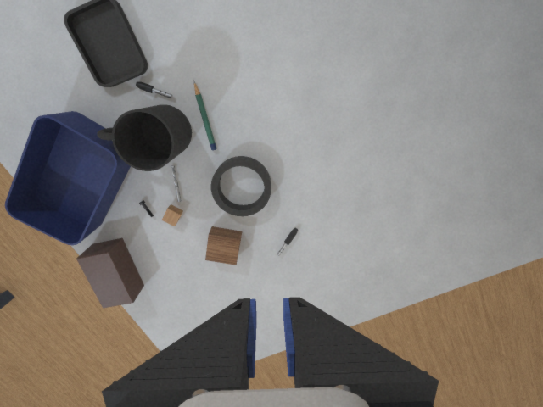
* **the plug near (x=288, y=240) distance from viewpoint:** 53.6 cm
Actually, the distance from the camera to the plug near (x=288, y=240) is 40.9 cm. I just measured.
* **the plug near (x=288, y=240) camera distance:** 40.9 cm
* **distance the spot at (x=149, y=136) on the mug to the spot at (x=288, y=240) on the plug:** 22.1 cm
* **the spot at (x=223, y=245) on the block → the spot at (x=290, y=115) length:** 18.6 cm
